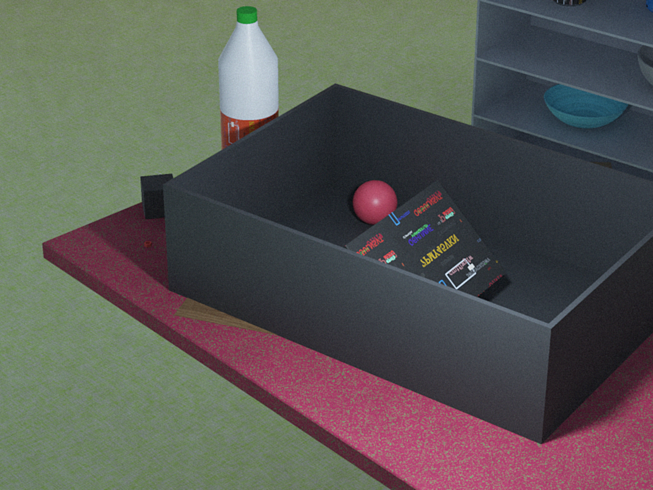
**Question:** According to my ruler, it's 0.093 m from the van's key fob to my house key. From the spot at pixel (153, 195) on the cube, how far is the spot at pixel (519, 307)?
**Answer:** 0.58 m

